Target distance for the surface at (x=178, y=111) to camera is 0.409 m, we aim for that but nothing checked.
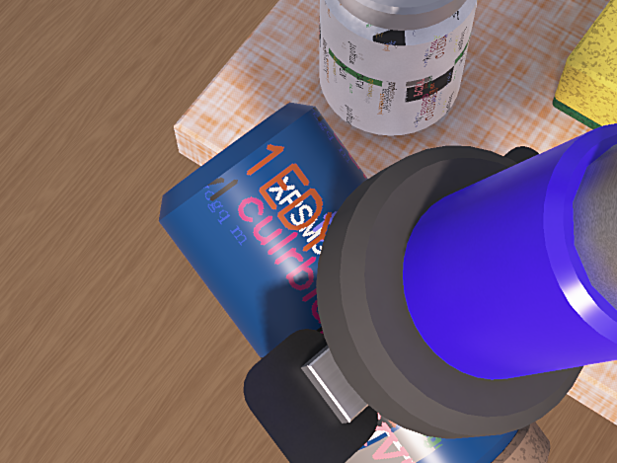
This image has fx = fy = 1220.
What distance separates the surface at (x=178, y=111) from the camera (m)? The camera is 1.599 m from the surface at (x=178, y=111).
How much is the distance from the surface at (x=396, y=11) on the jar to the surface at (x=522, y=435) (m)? Roughly 0.178 m.
